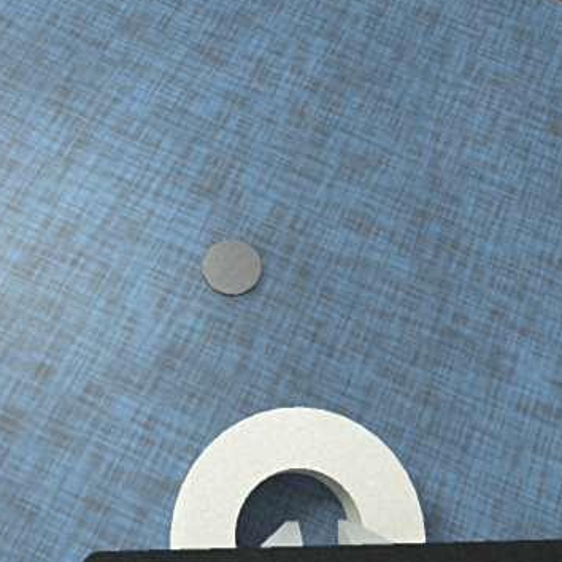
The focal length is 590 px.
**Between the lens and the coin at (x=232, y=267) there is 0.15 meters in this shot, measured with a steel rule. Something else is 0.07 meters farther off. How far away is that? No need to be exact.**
0.22 meters

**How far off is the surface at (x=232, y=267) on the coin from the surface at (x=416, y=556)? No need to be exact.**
0.1 meters

